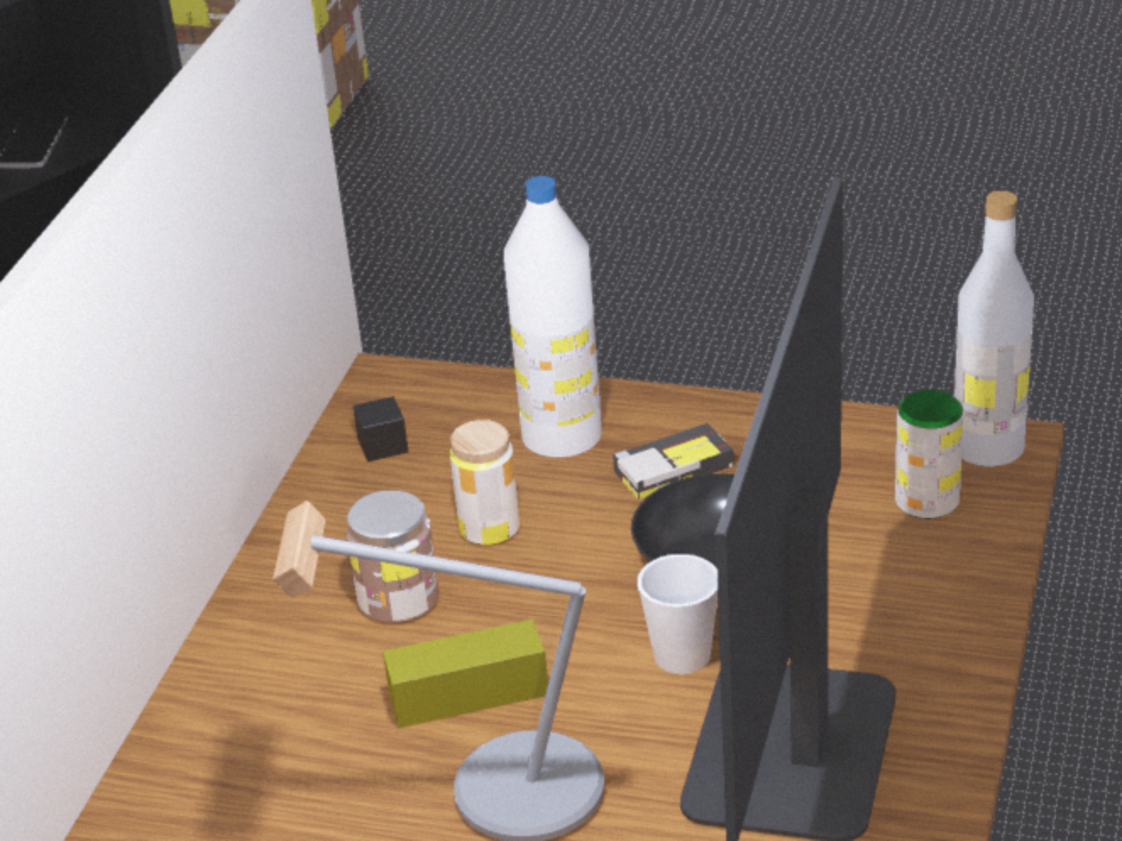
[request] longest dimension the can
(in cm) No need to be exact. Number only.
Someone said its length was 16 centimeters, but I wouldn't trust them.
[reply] 13
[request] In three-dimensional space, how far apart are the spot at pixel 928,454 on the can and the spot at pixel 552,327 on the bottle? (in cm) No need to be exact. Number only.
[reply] 41
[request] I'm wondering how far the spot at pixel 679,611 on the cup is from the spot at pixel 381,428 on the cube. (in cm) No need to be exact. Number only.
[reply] 50
